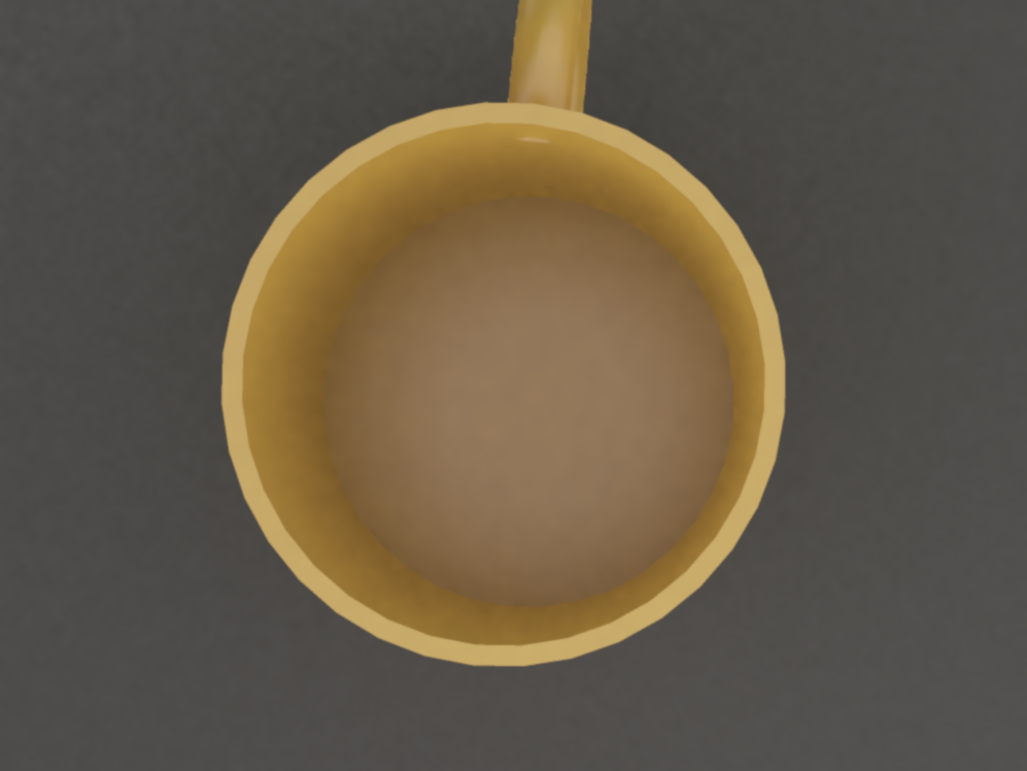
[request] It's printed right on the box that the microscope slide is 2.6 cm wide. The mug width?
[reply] 8.2 cm.
